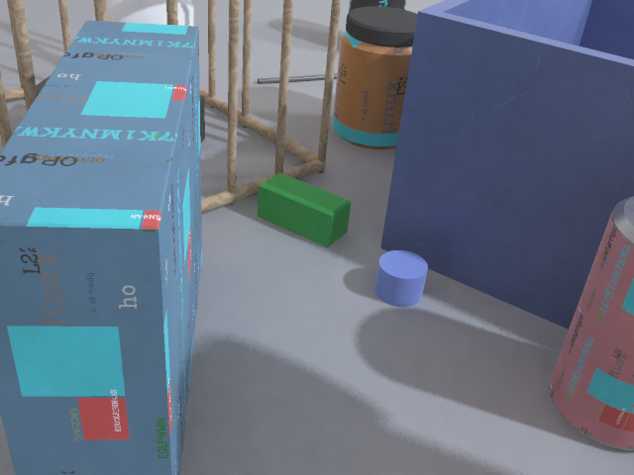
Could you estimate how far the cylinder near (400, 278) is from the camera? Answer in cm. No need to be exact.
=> 44
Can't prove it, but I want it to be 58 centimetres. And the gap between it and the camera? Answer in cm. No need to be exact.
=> 44
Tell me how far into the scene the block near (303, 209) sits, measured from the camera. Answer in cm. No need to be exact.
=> 50
